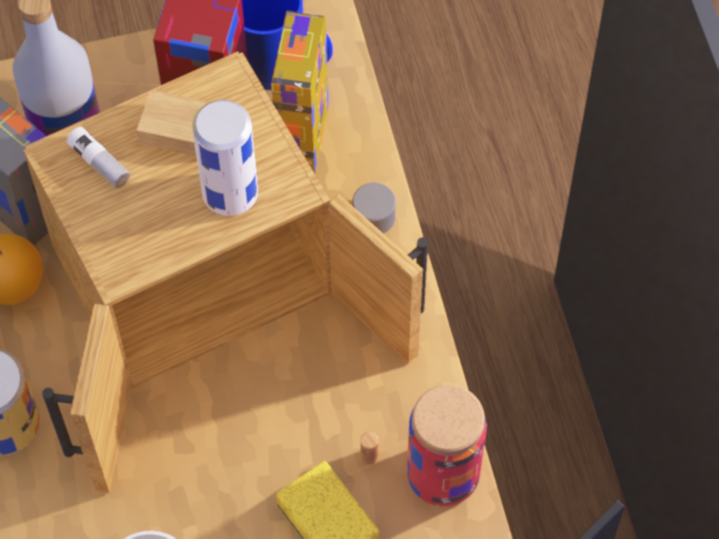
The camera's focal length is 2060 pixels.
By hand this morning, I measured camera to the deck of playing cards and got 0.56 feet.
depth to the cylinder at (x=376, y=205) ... 7 feet
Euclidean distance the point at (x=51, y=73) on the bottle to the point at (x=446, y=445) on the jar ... 2 feet
